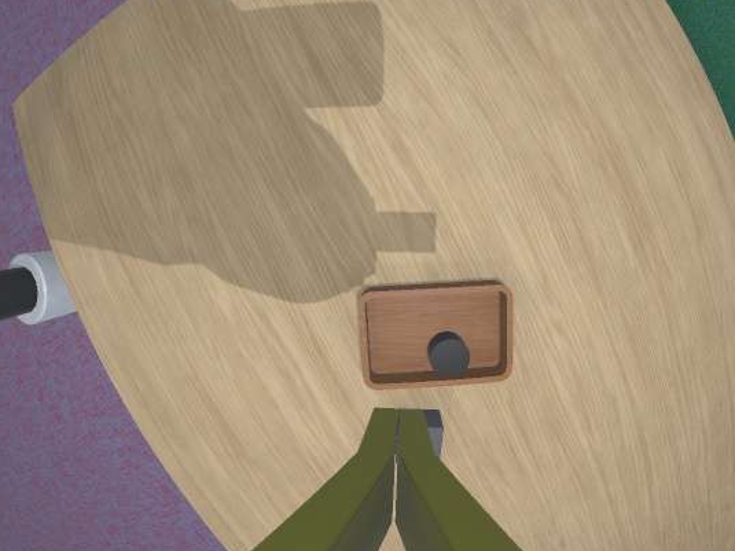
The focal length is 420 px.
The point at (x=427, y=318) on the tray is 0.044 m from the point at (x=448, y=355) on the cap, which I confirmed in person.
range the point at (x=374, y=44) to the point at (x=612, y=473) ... 0.551 m.
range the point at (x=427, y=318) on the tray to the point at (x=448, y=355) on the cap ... 0.044 m.
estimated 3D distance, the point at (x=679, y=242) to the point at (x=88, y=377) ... 1.529 m.
